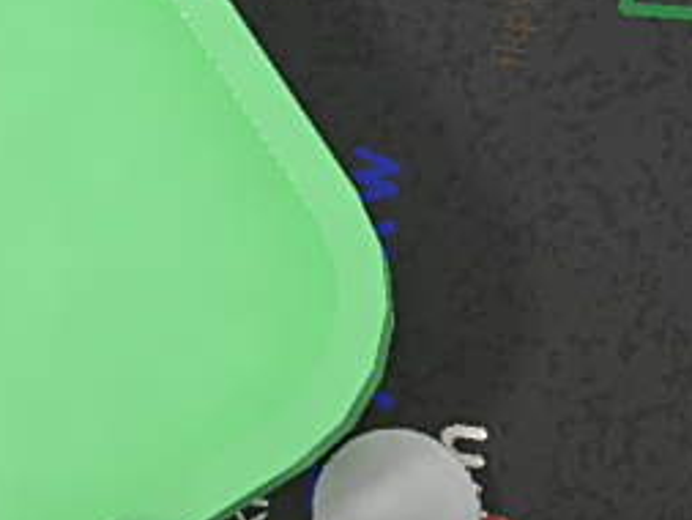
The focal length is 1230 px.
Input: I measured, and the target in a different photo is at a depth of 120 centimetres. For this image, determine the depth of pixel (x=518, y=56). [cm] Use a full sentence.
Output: The range from the camera to pixel (x=518, y=56) is 15.6 cm.
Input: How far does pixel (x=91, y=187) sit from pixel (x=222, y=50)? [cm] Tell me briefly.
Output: Straight-line distance, pixel (x=222, y=50) to pixel (x=91, y=187): 2.5 cm.
